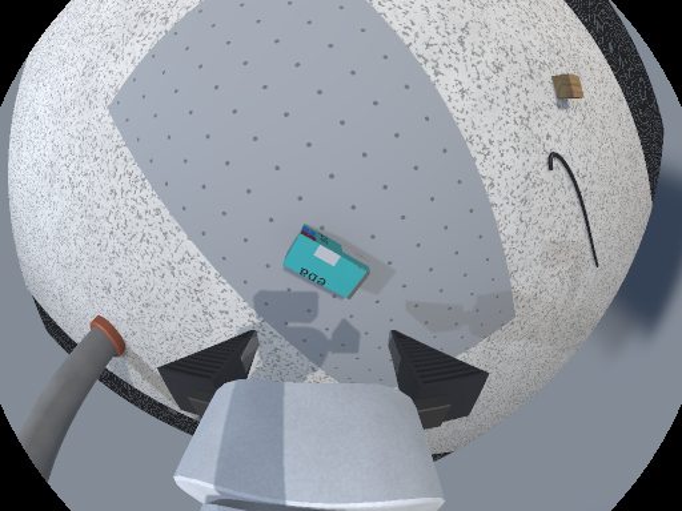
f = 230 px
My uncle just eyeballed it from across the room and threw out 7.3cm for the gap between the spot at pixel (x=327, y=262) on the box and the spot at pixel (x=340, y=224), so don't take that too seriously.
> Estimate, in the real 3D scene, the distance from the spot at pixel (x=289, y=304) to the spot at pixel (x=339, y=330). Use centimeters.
6.6
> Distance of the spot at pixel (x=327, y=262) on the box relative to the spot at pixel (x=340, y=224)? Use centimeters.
4
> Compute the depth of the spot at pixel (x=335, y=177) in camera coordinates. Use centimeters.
18.9
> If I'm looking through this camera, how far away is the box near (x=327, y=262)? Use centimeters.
19
